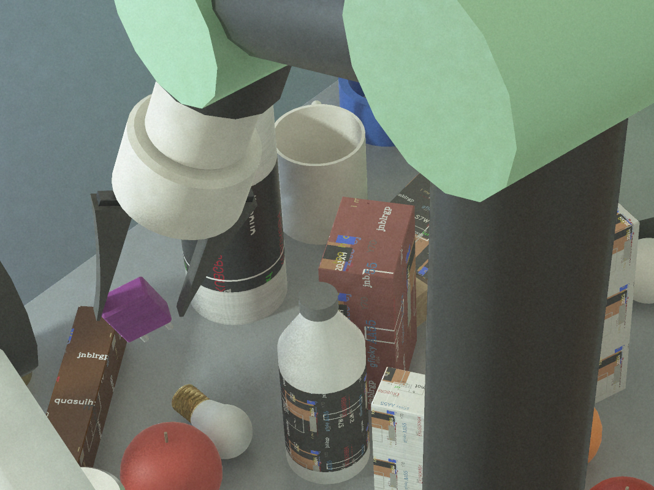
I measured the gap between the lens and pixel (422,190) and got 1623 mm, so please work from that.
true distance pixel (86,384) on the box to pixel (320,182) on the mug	248 mm.
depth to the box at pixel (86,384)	1476 mm.
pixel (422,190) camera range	1623 mm.
